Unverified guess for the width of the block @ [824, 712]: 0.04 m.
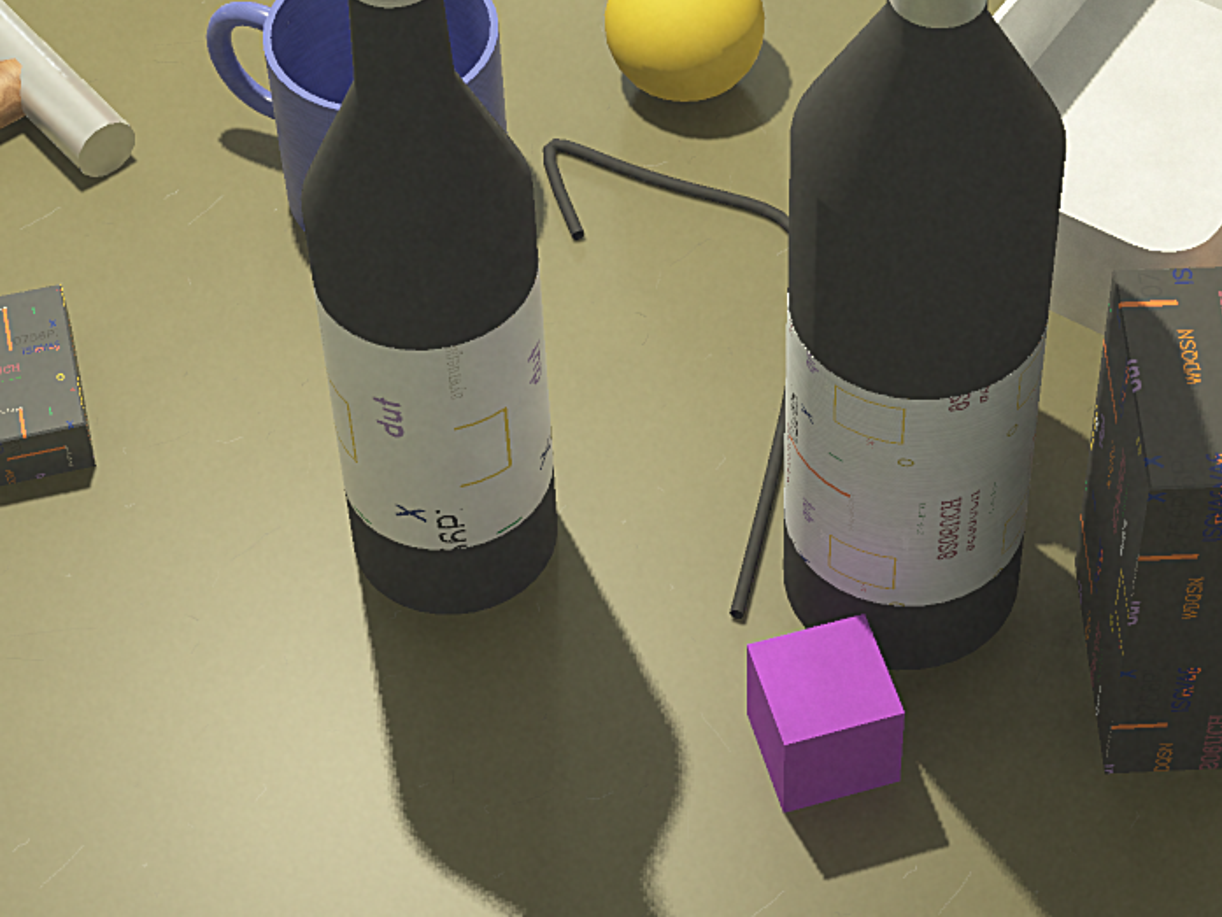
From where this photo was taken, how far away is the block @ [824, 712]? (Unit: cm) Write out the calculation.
Actual size ≈ 5.2 cm
Opposite edges: (755, 731), (894, 693)
Size in pixels = √((894 - 755)² + (731 - 693)²) = 144 px
Focal length ≈ 3130 px
Depth = focal length × actual size / size in pixels = 3130 × 5.2 / 144 = 113.0 cm
